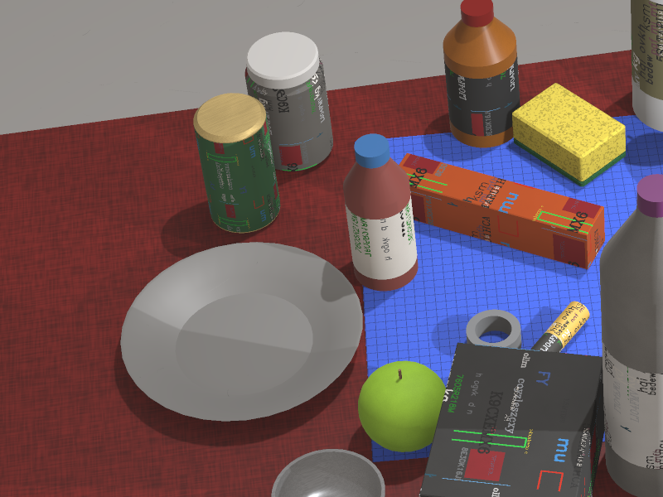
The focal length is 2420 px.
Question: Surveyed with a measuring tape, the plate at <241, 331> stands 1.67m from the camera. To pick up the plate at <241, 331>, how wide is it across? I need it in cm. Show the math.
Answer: Depth ~ 167.0 cm (from the question)
Edge pixels: (122, 353), (360, 310)
Apparent size = sqrt((360 - 122)**2 + (353 - 310)**2) = 242 px
Physical size = depth * apparent size / focal length = 167.0 * 242 / 2420 = 16.7 cm
